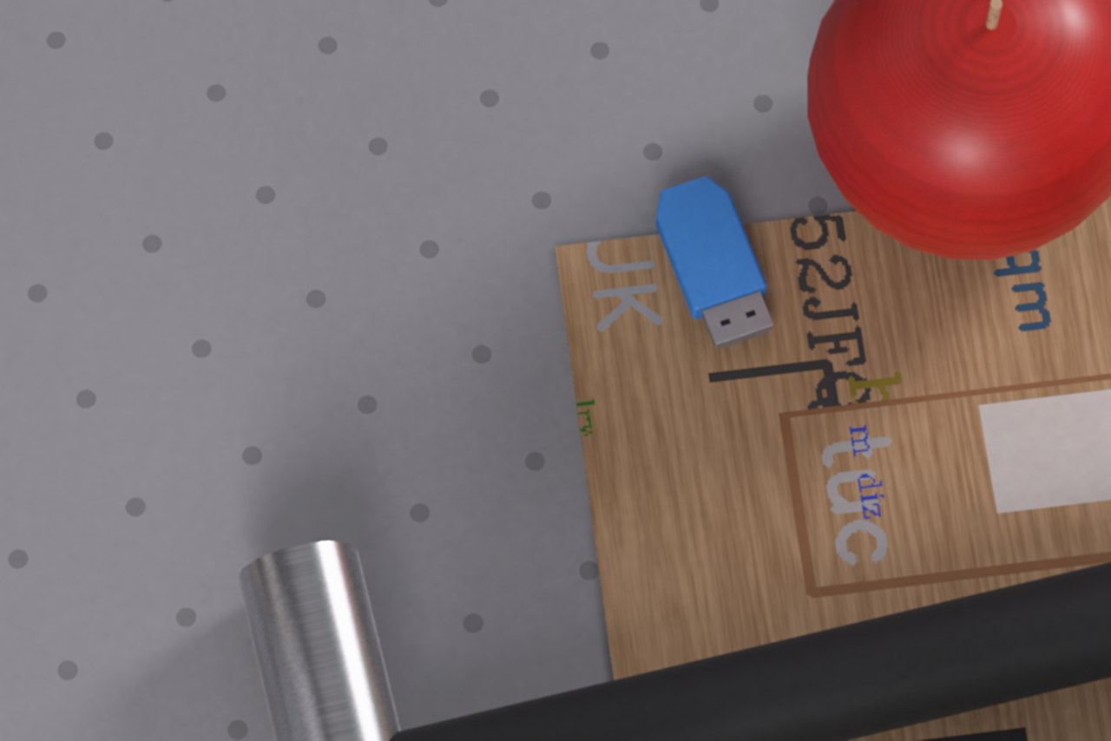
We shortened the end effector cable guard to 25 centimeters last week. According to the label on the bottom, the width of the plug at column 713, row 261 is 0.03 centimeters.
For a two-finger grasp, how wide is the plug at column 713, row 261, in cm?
It looks closer to 1.8 centimeters, so I'd double-check that 0.03 centimeters.

